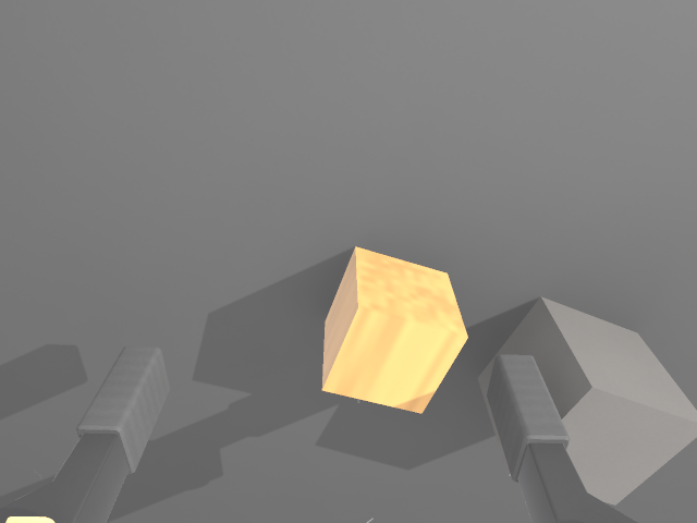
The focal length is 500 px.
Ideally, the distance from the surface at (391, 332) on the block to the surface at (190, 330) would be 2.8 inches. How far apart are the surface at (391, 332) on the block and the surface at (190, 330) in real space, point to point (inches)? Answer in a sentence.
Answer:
A string stretched from the surface at (391, 332) on the block to the surface at (190, 330) would measure 2.3 inches.
